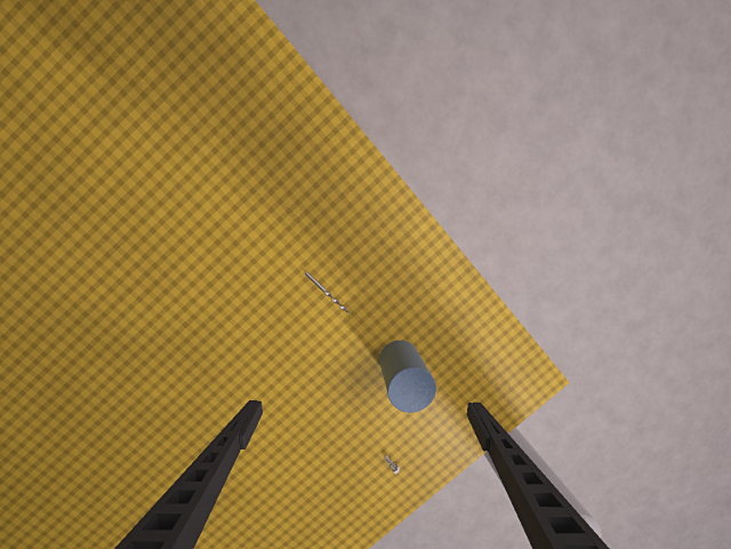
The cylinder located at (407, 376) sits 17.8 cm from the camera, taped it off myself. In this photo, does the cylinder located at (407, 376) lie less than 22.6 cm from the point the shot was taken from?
Yes
